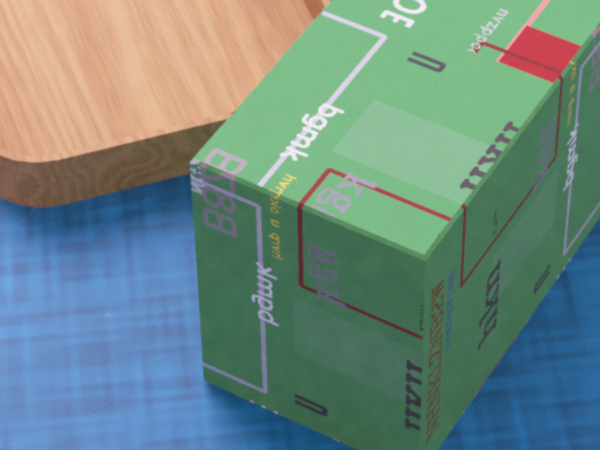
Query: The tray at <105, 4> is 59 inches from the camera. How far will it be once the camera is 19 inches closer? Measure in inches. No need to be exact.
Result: 40 inches
